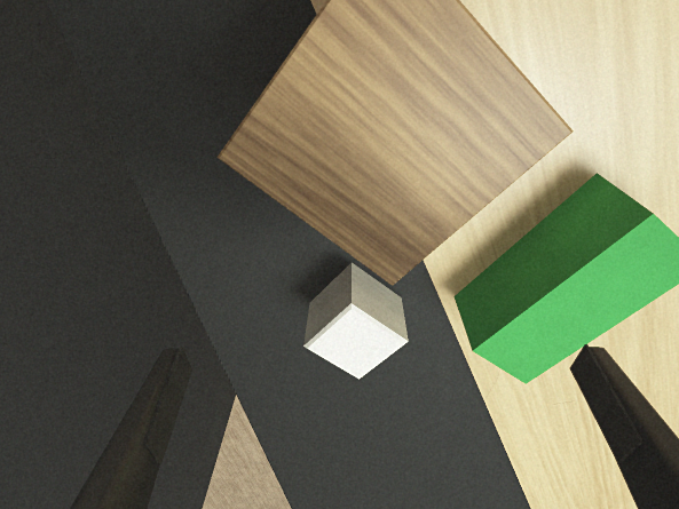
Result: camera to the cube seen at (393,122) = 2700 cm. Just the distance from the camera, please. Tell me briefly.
Roughly 9.2 cm. The 2700 cm figure must have the wrong number or unit.

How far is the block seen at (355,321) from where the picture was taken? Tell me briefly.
Maybe 16.5 cm.

